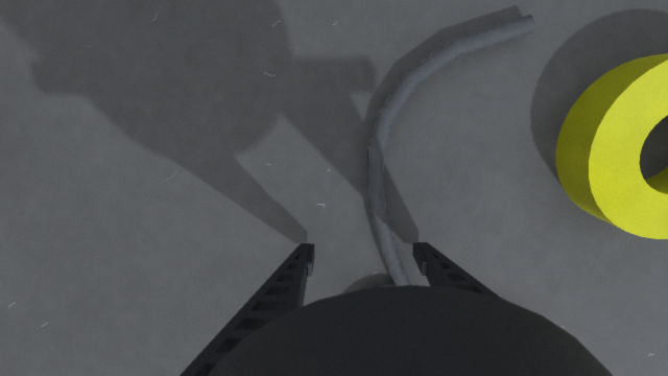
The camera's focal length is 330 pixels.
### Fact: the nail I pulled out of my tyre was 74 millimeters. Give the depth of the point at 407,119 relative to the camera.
Approximately 134 millimeters.

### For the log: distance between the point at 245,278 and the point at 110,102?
About 94 millimeters.

